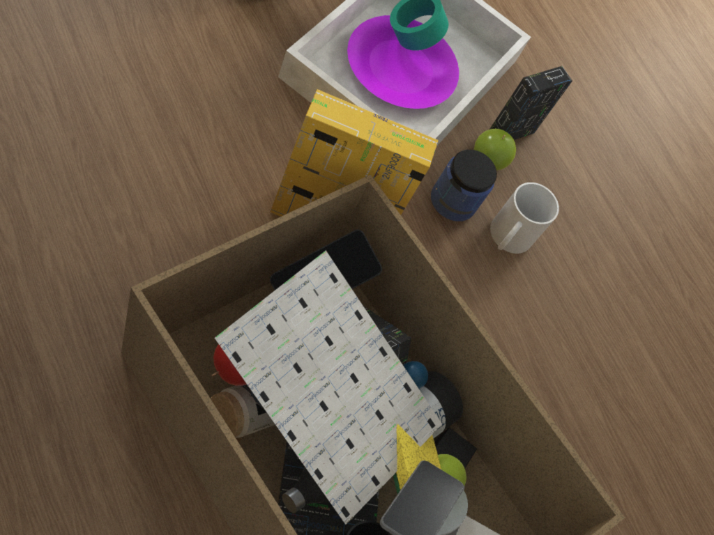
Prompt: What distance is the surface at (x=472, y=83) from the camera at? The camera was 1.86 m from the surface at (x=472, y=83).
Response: 1.86 m

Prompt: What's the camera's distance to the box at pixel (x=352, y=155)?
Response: approximately 1.42 m

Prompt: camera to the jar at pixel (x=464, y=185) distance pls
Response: approximately 1.61 m

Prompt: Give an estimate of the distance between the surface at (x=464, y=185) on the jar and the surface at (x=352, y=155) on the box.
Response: approximately 0.27 m

